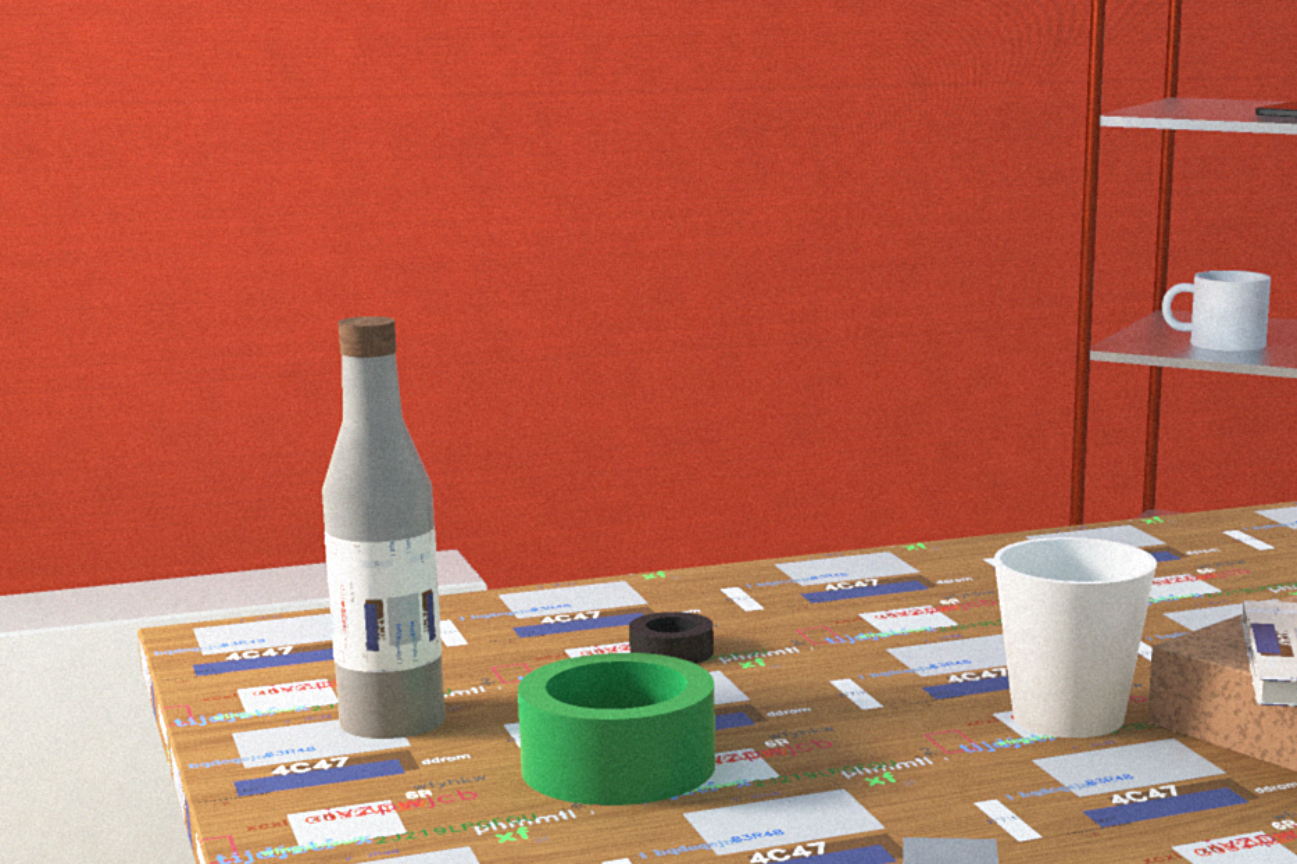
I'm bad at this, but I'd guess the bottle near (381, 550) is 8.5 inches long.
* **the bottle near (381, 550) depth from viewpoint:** 45.4 inches
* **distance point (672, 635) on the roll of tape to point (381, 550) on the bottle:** 8.5 inches
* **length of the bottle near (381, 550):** 9.2 inches
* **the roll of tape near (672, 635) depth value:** 51.3 inches
